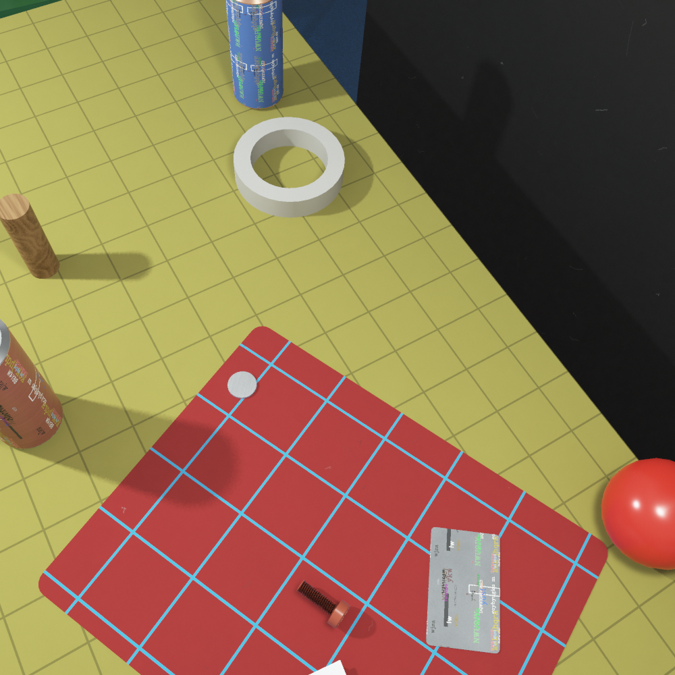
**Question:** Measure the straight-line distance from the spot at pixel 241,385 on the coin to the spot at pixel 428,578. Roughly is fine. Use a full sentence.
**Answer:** Going straight from the spot at pixel 241,385 on the coin to the spot at pixel 428,578 covers 22 cm.

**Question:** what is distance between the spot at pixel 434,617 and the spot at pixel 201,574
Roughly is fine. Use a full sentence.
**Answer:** A string stretched from the spot at pixel 434,617 to the spot at pixel 201,574 would measure 18 cm.

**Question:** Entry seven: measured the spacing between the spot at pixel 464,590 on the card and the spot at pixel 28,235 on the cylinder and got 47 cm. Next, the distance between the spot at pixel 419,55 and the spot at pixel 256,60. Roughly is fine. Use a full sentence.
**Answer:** The straight-line distance between the spot at pixel 419,55 and the spot at pixel 256,60 is 42 cm.

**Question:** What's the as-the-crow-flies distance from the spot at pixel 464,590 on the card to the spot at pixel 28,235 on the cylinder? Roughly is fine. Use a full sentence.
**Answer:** The segment joining the spot at pixel 464,590 on the card and the spot at pixel 28,235 on the cylinder has a length of 47 cm.

